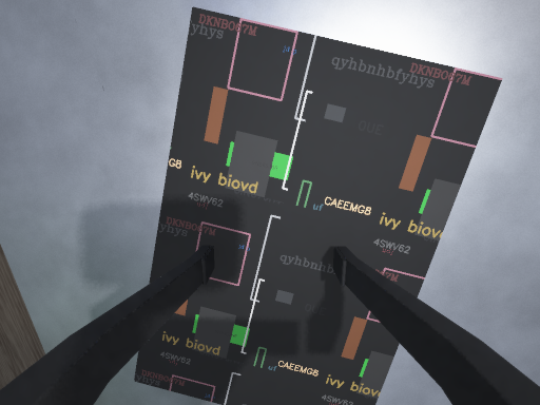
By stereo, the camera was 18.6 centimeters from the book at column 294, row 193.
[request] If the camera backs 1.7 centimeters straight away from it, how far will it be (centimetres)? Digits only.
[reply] 20.3
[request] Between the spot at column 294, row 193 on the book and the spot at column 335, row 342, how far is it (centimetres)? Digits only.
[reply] 12.3
